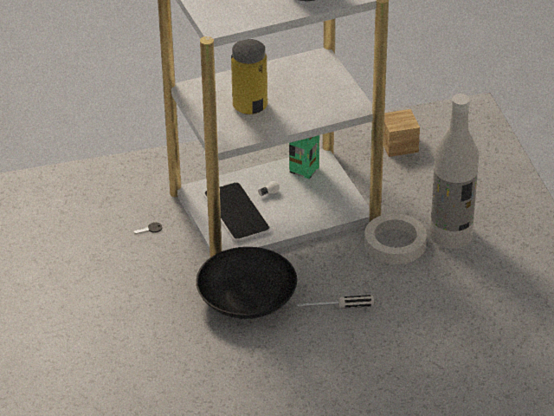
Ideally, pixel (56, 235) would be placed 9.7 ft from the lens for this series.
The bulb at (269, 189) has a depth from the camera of 10.5 ft.
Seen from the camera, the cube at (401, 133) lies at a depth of 10.8 ft.
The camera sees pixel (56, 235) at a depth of 10.4 ft.
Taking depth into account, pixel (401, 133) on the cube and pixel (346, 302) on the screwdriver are 1.4 ft apart.
